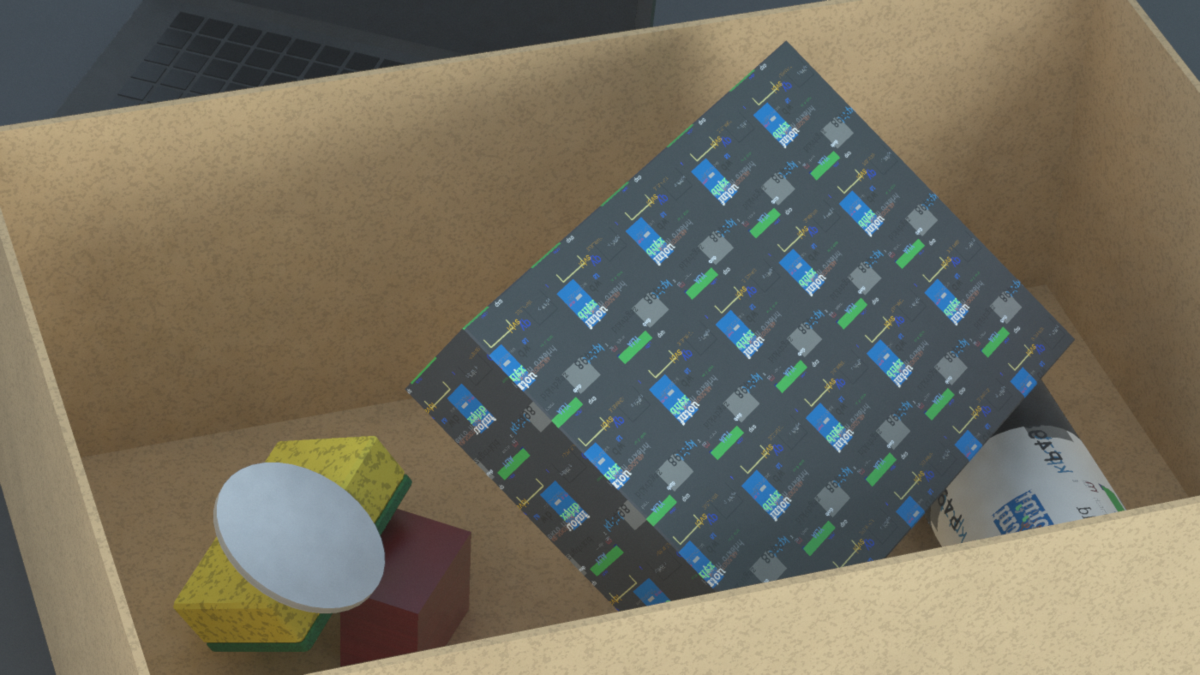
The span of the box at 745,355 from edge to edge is 0.7 feet.
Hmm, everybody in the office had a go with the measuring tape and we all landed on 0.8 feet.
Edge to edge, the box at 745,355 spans 0.8 feet.
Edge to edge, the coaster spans 0.3 feet.
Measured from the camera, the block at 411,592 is 6.5 feet away.
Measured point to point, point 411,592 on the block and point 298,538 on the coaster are 0.3 feet apart.
